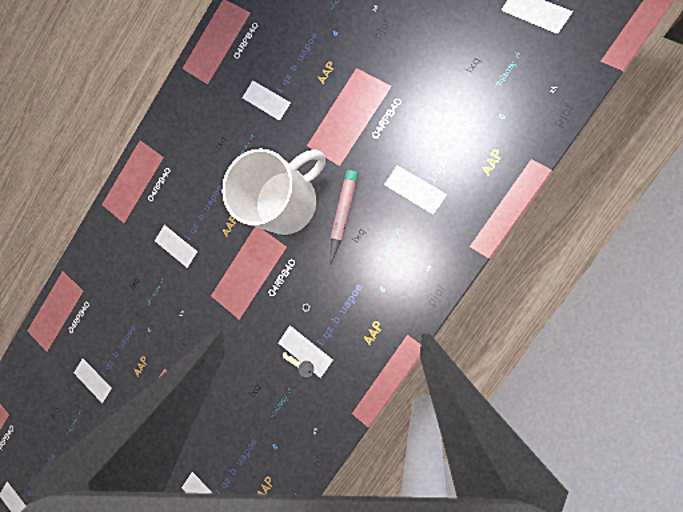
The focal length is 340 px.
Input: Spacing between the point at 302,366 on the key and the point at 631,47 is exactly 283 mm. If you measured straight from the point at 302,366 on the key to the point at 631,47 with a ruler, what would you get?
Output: That's given as 283 mm.
